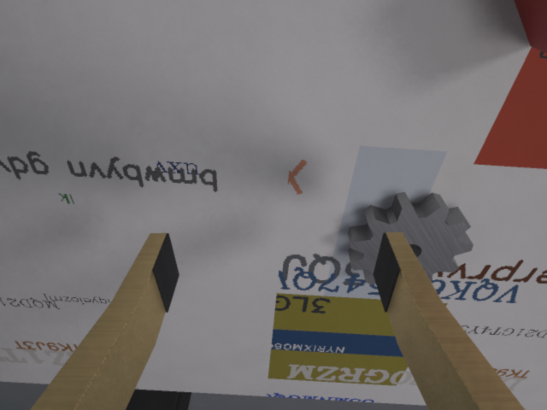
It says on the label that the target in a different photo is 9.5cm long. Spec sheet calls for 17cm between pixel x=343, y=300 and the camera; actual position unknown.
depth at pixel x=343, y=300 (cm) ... 20
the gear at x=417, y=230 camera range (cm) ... 15
